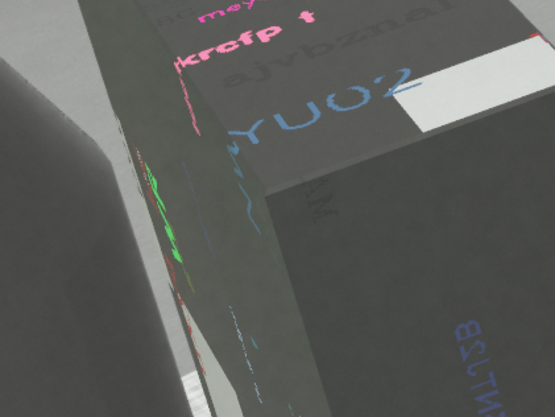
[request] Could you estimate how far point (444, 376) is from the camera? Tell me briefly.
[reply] Around 67 centimeters.
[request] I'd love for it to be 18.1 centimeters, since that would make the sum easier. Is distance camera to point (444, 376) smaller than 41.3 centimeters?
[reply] No.
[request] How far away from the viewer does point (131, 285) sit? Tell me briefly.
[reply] Looks like 45.4 centimeters.
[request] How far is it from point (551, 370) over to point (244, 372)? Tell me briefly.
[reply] I get 12.9 centimeters.
